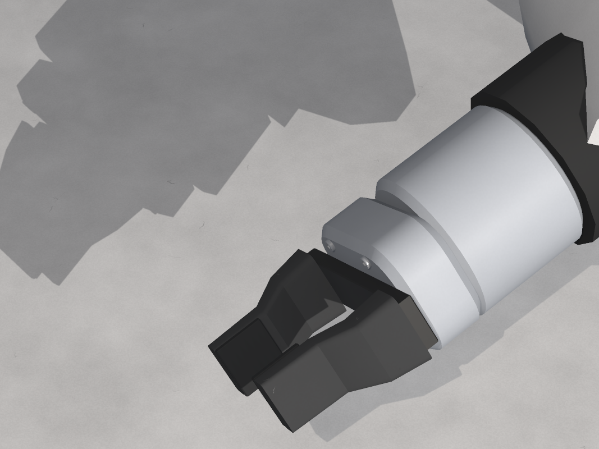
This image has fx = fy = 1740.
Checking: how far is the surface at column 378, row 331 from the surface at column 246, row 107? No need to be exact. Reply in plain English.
Taking depth into account, the surface at column 378, row 331 and the surface at column 246, row 107 are 0.33 metres apart.
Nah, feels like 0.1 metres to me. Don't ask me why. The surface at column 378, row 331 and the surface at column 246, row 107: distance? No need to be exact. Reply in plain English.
As the crow flies, the surface at column 378, row 331 to the surface at column 246, row 107 is 0.33 metres.
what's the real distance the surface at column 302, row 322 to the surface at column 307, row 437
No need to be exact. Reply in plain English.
Straight-line distance, the surface at column 302, row 322 to the surface at column 307, row 437: 0.1 metres.
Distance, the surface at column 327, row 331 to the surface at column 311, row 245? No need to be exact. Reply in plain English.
Measured in 3D, the distance from the surface at column 327, row 331 to the surface at column 311, row 245 is 0.23 metres.
